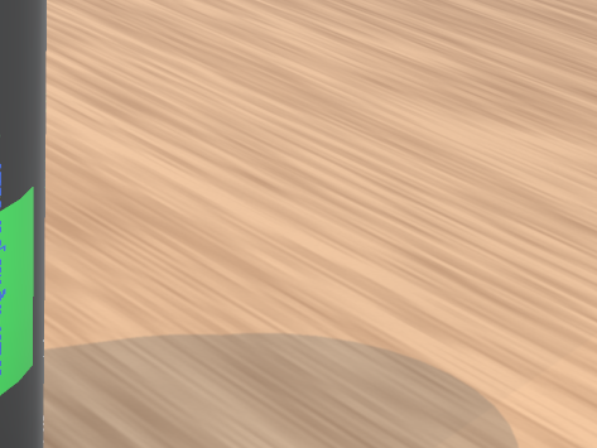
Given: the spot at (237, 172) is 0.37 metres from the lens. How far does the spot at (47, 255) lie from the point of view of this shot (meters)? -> 0.33
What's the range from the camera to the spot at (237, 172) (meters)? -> 0.37
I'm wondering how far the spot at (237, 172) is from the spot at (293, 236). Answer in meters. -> 0.031
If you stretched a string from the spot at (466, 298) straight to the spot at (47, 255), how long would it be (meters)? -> 0.07
